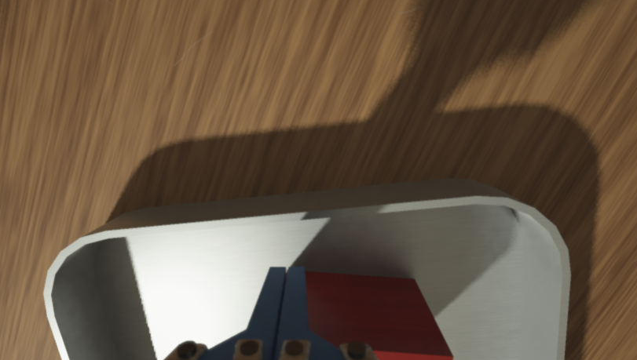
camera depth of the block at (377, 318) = 13.2 centimetres
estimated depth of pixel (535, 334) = 15.7 centimetres
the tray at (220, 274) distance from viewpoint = 16.7 centimetres
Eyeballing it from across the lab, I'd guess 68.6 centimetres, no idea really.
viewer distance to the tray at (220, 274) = 16.7 centimetres
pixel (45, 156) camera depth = 15.7 centimetres
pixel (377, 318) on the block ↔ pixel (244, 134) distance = 9.9 centimetres
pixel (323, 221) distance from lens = 15.9 centimetres
